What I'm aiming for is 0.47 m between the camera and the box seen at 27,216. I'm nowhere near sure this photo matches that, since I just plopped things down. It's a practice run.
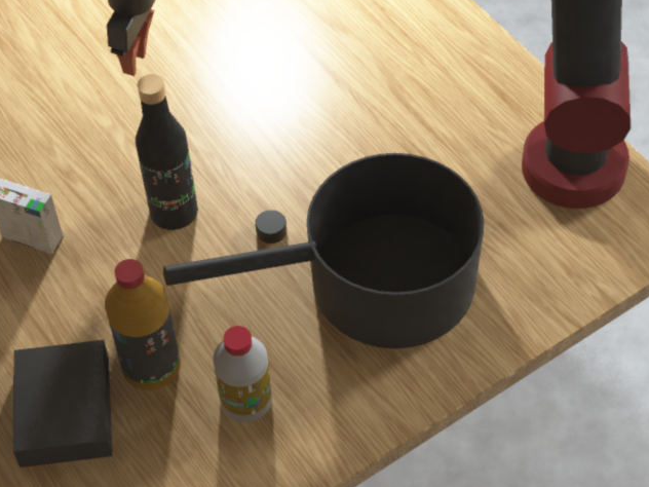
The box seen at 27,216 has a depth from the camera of 1.71 m.
